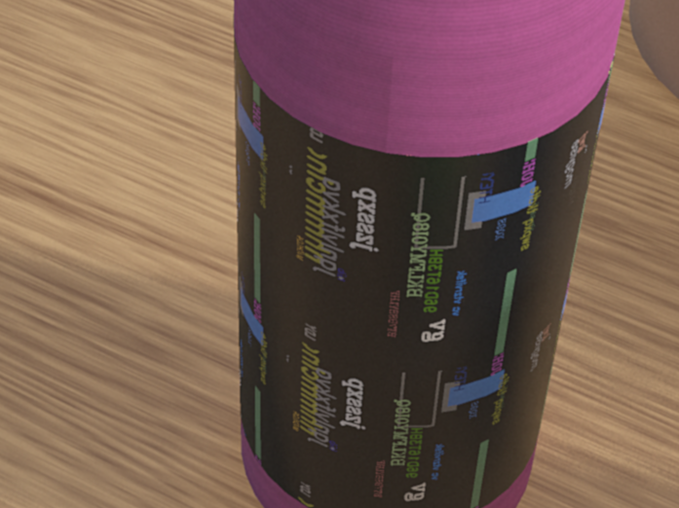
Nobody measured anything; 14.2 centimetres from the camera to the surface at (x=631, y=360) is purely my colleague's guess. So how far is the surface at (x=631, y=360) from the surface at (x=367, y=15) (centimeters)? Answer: 17.7 centimetres.
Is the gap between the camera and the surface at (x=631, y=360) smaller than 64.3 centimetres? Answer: Yes.
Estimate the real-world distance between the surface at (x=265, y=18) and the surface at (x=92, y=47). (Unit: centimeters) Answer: 21.8 centimetres.
